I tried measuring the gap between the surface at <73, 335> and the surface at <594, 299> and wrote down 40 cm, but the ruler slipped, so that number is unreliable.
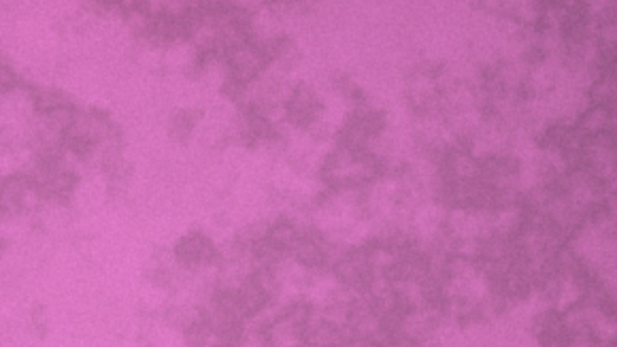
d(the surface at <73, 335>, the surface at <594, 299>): 35.2 cm
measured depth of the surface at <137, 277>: 50.5 cm
